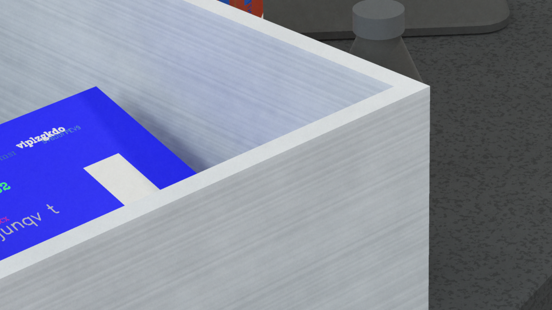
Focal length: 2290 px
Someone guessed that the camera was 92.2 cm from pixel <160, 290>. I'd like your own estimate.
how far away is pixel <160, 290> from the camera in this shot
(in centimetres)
112.7 cm
